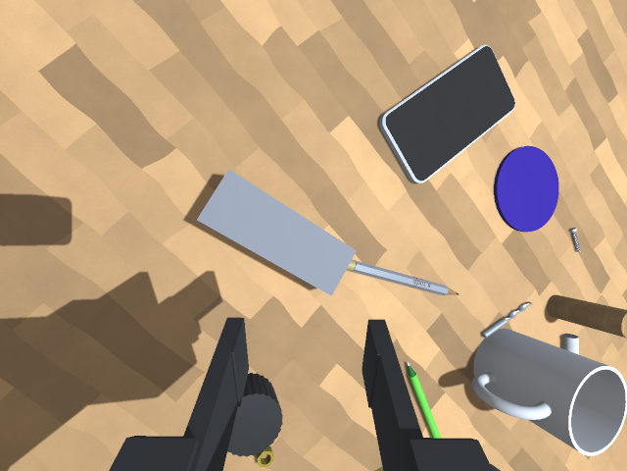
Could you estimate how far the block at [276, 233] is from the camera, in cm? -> 21.6 centimeters
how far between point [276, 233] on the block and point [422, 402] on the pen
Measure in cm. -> 22.3 centimeters
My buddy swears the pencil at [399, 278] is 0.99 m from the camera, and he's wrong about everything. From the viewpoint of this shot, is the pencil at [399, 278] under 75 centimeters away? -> yes
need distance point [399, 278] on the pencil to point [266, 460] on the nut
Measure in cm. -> 18.9 centimeters
